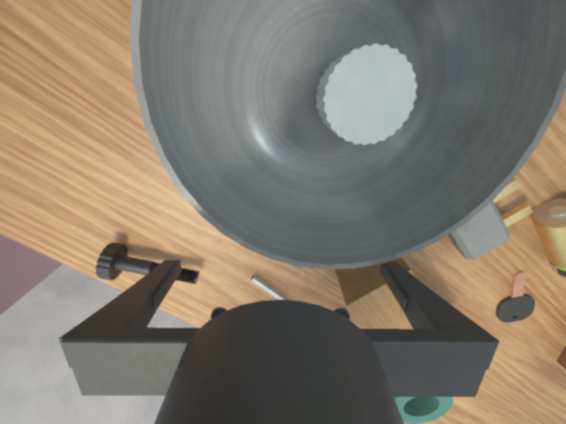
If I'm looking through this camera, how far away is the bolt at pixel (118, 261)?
0.17 metres.

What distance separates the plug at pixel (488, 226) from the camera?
0.16 metres.

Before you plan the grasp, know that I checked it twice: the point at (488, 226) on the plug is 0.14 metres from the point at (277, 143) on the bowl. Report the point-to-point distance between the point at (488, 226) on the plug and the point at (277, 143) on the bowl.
0.14 metres.

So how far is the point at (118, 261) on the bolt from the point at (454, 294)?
0.25 metres.

